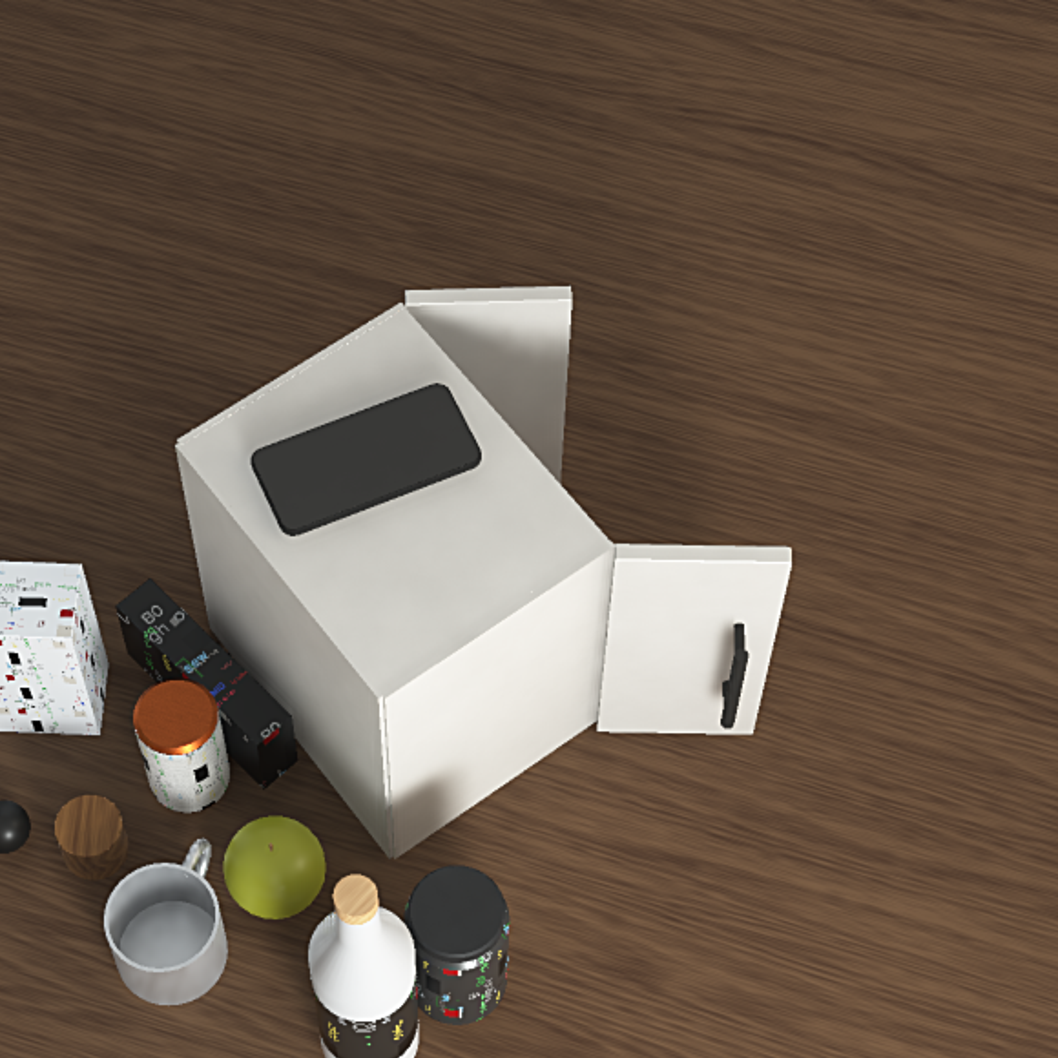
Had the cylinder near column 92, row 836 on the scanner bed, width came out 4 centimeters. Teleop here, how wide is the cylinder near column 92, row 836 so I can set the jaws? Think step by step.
Real size = 4.0 cm (from the question)
So the width is 4.0 cm.
